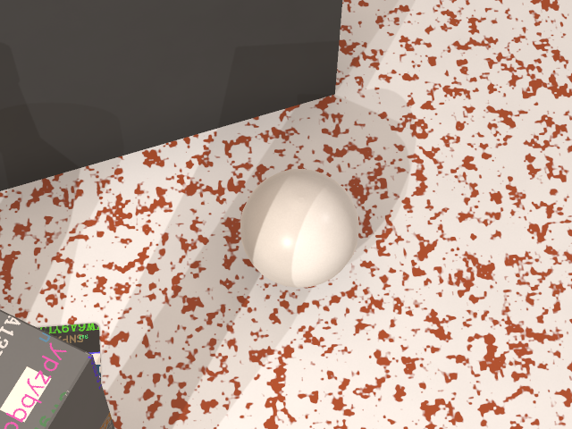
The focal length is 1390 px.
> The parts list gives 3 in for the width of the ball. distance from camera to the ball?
Depth: 34.4 in.
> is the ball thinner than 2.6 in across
no
